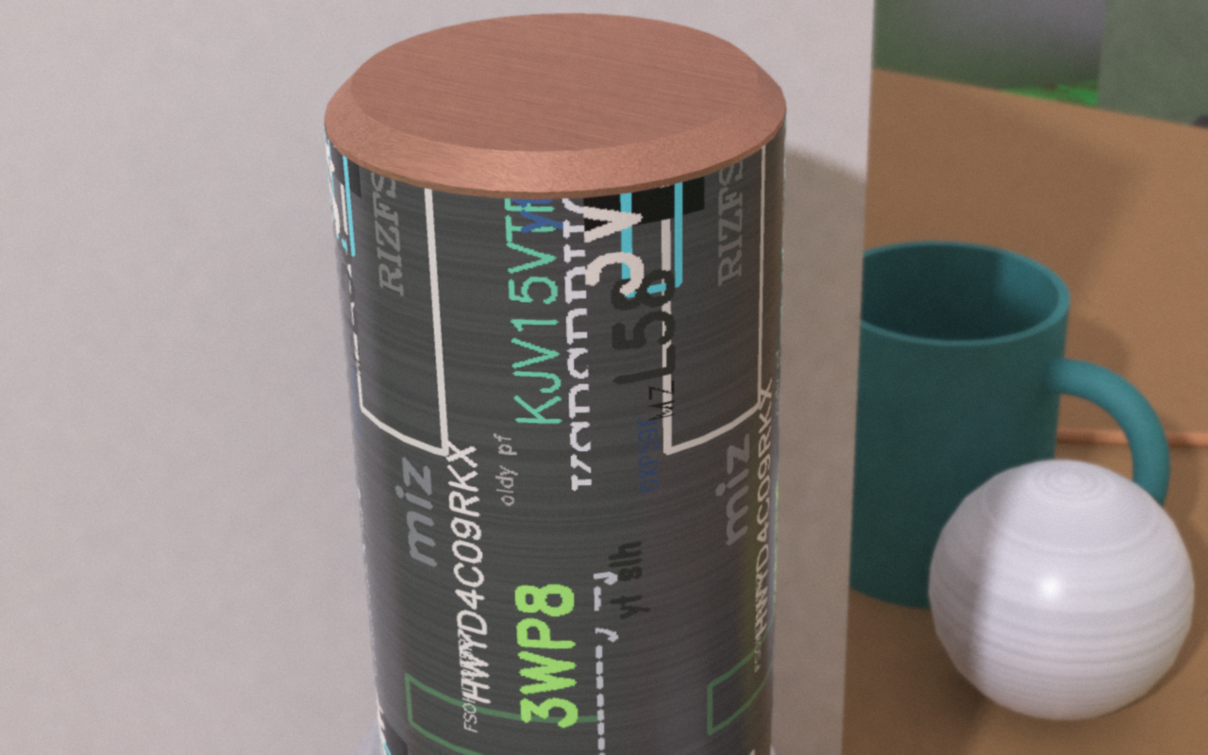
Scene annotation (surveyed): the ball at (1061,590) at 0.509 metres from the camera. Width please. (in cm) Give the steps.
Distance = 50.9 cm (from the question)
Opposite edges: (968, 496), (1155, 683)
Size in pixels = sqrt((1155 - 968)^2 + (683 - 496)^2) = 264 px
Focal length: about 2020 px
True size = distance * size in pixels / focal length = 50.9 * 264 / 2020 = 6.7 cm
